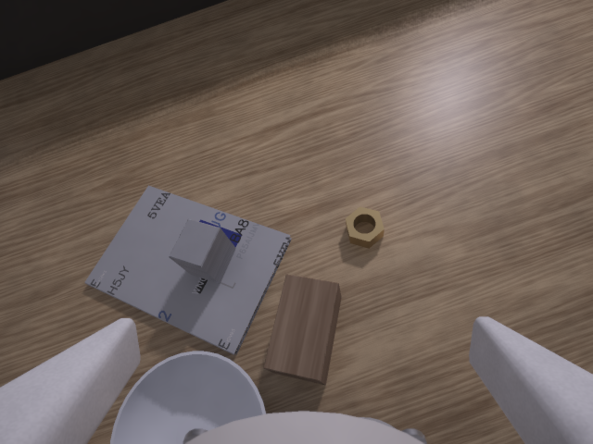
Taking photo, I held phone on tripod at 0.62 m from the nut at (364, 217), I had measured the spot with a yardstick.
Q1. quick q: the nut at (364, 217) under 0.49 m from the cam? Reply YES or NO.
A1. NO

